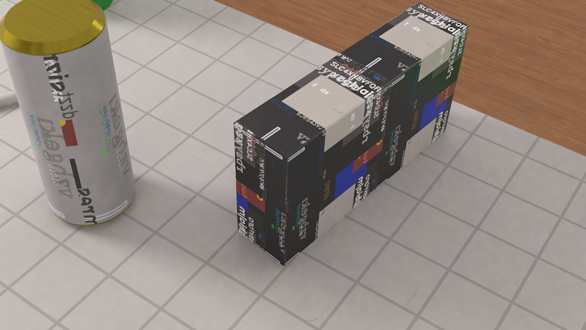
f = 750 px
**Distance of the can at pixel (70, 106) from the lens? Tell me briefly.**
384 mm or so.

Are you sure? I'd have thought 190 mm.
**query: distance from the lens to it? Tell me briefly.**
384 mm.

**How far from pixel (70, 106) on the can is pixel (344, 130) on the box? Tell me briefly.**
Around 144 mm.

